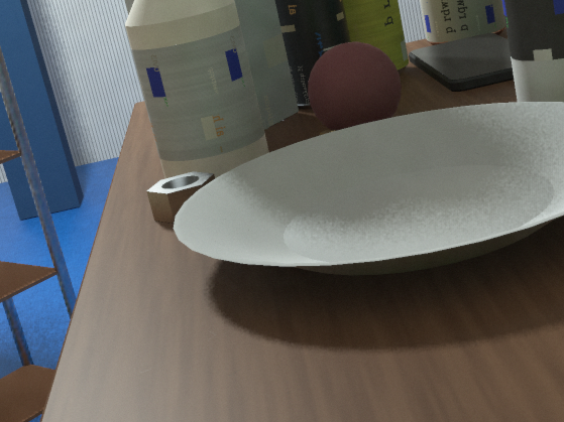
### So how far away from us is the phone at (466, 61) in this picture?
30.7 in

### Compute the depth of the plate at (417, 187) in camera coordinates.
21.1 in

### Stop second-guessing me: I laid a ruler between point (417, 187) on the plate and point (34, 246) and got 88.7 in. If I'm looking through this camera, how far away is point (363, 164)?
20.9 in

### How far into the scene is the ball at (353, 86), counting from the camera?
23.2 in

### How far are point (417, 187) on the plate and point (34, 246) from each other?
88.7 in

